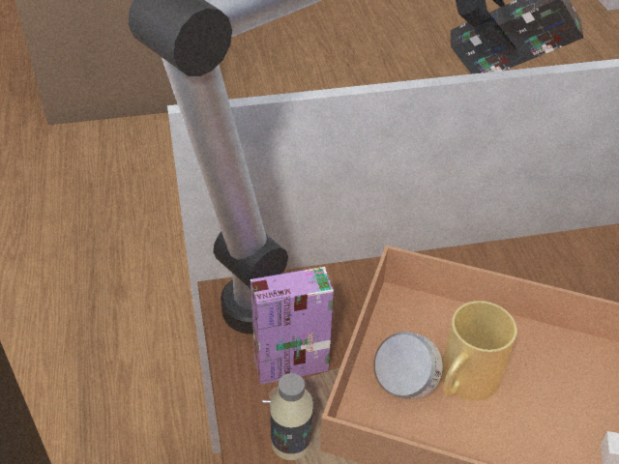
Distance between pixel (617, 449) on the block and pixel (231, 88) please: 2124 mm
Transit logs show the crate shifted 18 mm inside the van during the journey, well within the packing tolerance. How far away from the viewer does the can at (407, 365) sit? 1016 mm
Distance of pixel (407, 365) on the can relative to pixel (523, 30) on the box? 549 mm
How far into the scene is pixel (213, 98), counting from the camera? 815 mm
